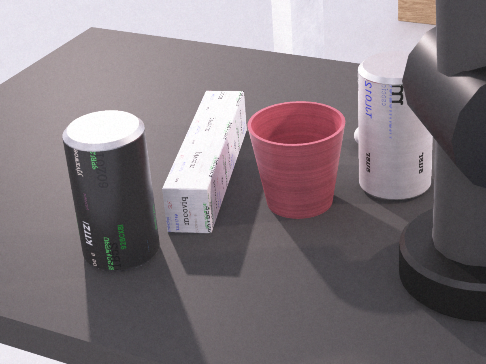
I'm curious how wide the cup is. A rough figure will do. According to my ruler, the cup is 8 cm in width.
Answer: 8 cm
